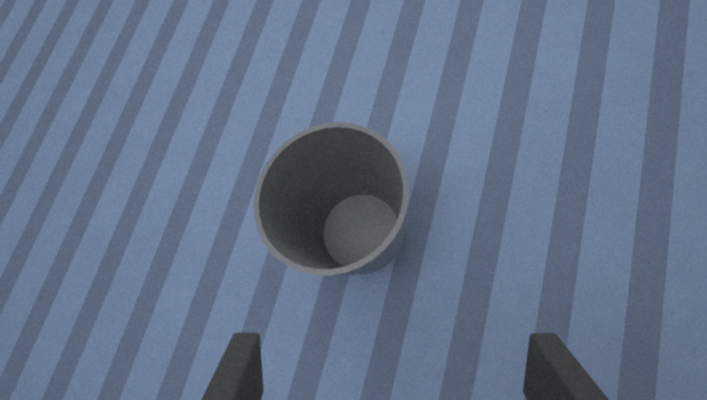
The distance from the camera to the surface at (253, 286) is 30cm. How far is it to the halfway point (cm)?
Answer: 15cm
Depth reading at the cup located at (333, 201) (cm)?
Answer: Approximately 29.5cm
